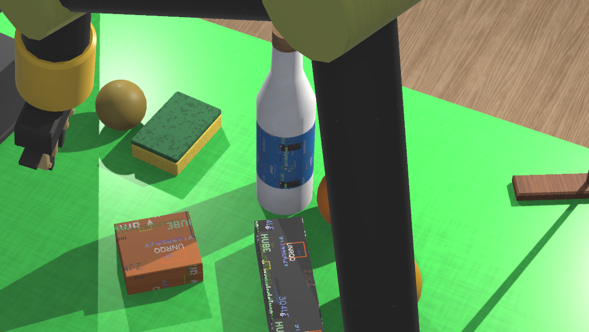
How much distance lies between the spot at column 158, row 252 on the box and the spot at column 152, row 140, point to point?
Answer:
6.4 inches
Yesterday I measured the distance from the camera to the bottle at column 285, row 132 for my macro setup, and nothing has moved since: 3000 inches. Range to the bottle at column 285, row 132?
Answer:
Roughly 54.1 inches. The 3000 inches figure must have the wrong number or unit.
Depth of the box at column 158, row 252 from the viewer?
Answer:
54.5 inches
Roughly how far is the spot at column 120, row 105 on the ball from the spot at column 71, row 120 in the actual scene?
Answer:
3.2 inches
